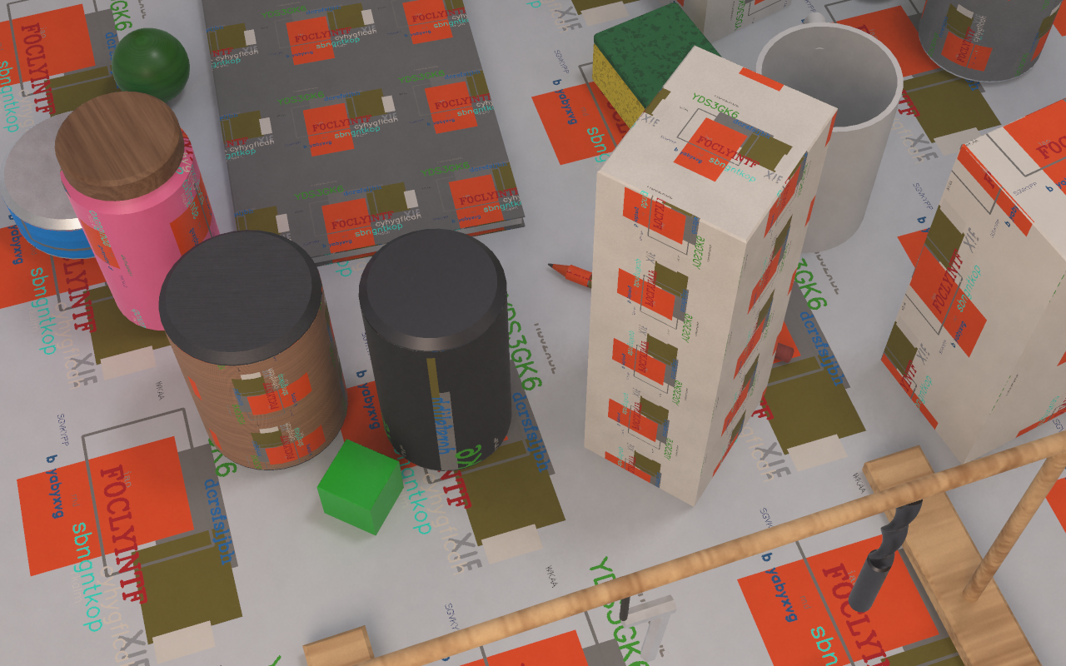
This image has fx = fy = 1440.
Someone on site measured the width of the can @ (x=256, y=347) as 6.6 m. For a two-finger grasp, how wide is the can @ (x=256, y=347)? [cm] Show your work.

6.6 m can't be right, so I'll go by the picture.
Depth ~ 66.3 cm
Opposite edges: (185, 379), (330, 320)
Size in the image = sqrt((330 - 185)**2 + (379 - 320)**2) = 157 px
Physical size = depth * size in the image / focal length = 66.3 * 157 / 1440 = 7.2 cm
